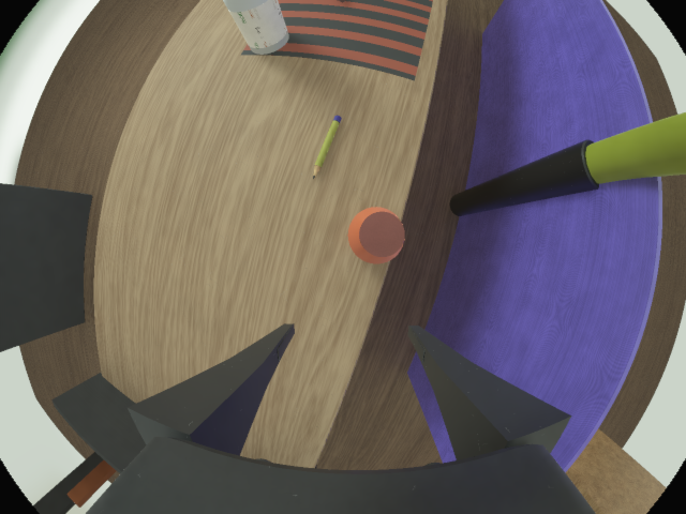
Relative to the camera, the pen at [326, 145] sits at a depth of 26.7cm.
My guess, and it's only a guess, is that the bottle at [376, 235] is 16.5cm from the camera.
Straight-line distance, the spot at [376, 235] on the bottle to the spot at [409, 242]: 76.1cm.
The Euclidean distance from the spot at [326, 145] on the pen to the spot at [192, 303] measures 27.3cm.
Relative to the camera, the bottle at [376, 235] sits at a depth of 16cm.
